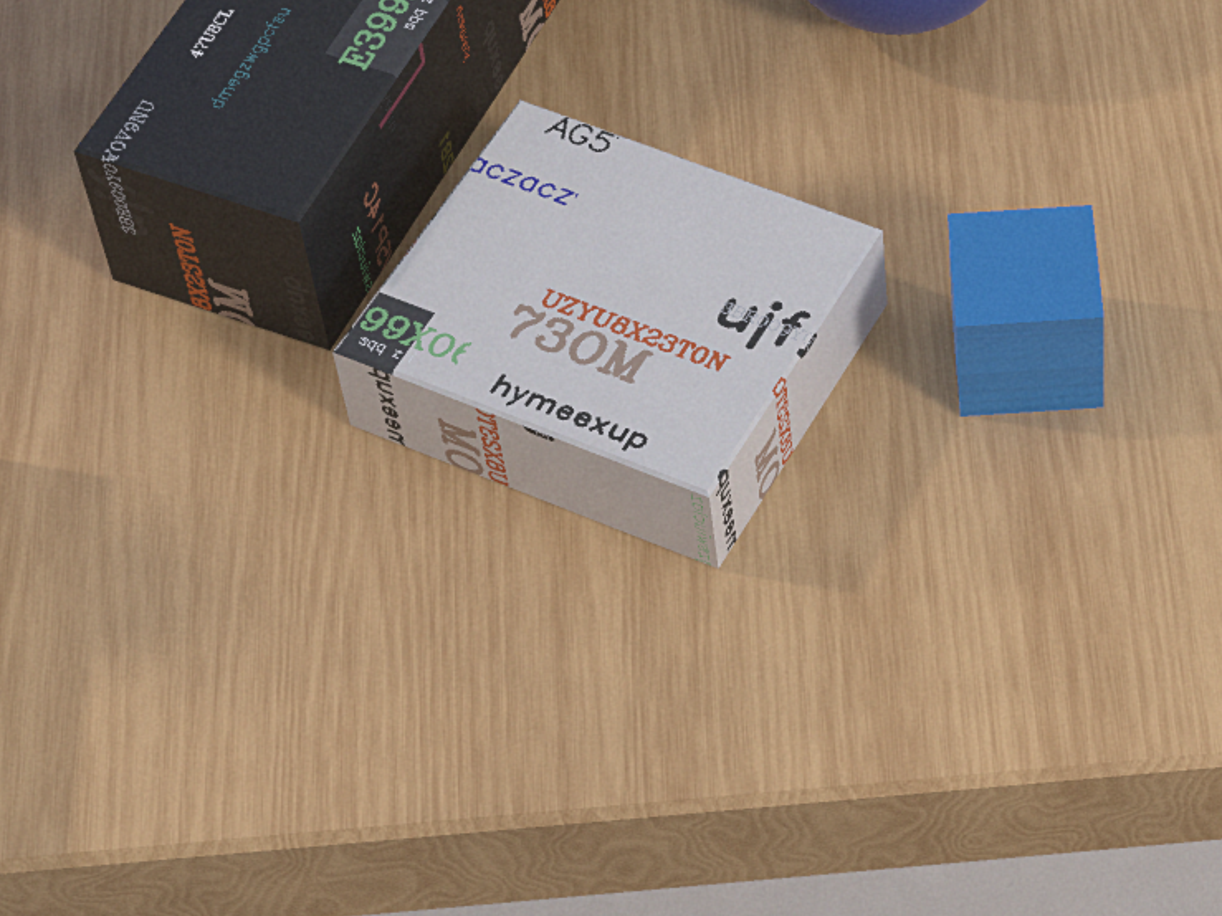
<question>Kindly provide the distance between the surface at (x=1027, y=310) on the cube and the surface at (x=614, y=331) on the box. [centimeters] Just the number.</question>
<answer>8.1</answer>
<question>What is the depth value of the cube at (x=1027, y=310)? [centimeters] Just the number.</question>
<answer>76.9</answer>
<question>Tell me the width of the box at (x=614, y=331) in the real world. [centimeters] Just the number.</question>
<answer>8.7</answer>
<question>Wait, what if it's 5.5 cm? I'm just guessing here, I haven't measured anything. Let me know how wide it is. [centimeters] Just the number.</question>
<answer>8.7</answer>
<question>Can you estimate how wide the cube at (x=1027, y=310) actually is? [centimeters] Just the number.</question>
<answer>2.9</answer>
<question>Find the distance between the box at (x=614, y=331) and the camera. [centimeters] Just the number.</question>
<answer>77.1</answer>
